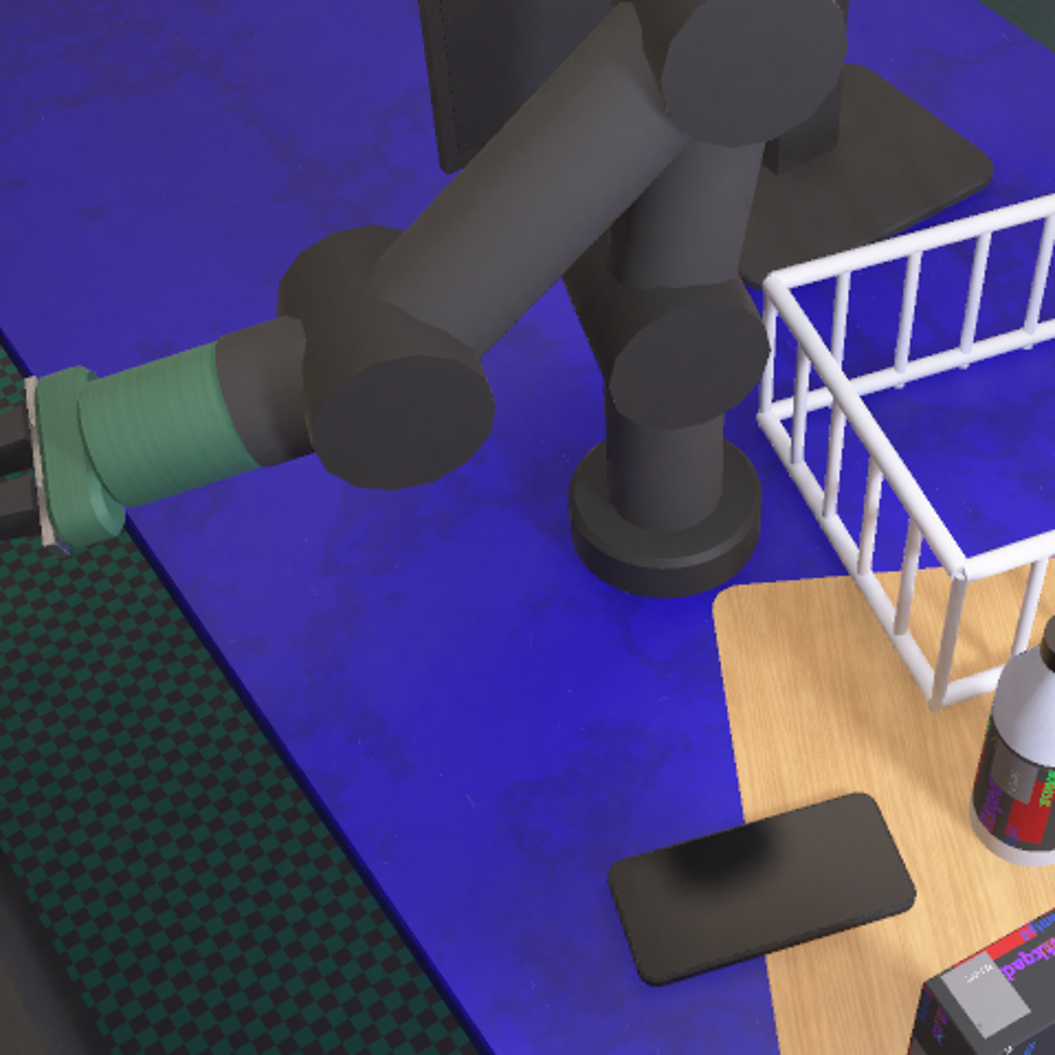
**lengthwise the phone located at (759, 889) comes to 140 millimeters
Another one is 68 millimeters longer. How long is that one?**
208 millimeters

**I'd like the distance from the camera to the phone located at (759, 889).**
854 millimeters

